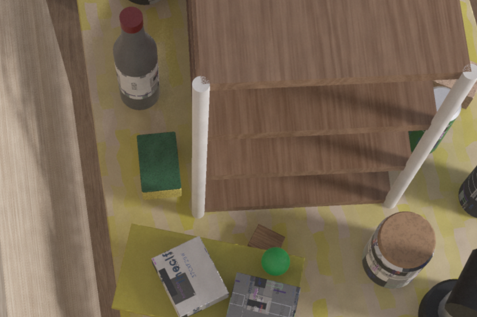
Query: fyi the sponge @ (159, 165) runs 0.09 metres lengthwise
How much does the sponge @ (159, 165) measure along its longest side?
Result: 0.09 metres.
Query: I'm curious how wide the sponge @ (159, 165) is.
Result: 0.05 metres.
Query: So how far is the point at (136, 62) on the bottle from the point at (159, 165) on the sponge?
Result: 0.15 metres.
